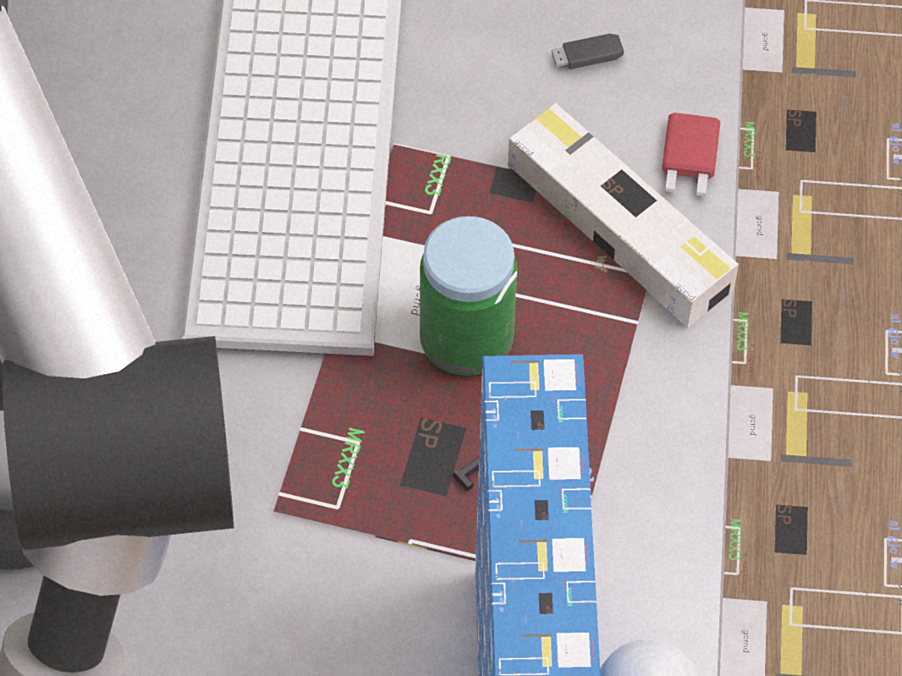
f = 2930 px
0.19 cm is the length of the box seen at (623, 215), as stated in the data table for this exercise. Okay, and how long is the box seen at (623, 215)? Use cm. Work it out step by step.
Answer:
0.19 cm can't be right, so I'll go by the picture.
Depth ~ 202.5 cm
Opposite edges: (525, 126), (719, 301)
Size in pixels = sqrt((719 - 525)**2 + (301 - 126)**2) = 261 px
Physical size = depth * size in pixels / focal length = 202.5 * 261 / 2930 = 18.0 cm
